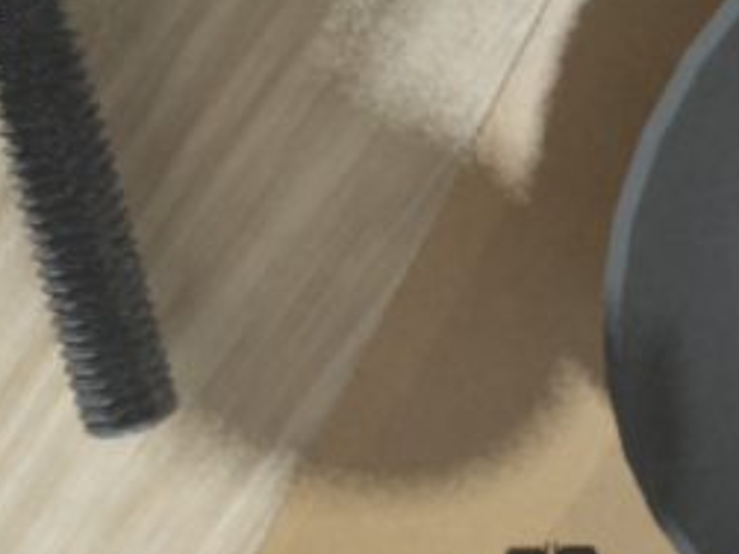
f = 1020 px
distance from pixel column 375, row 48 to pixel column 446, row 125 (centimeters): 2.2
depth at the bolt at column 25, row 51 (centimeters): 19.5
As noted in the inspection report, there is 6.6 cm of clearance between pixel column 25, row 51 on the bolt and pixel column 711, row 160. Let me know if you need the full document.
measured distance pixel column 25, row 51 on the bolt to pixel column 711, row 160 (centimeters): 6.6
